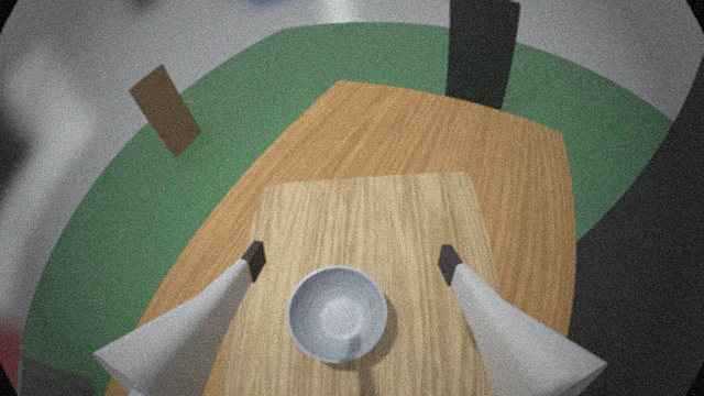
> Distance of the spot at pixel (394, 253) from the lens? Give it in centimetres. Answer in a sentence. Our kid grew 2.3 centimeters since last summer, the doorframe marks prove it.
Relative to the camera, the spot at pixel (394, 253) sits at a depth of 26.4 centimeters.
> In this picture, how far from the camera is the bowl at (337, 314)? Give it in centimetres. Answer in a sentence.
The distance from the camera to the bowl at (337, 314) is 22.8 centimeters.
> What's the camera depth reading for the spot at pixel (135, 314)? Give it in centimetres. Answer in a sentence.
In camera coordinates, the spot at pixel (135, 314) has a depth of 100.3 centimeters.
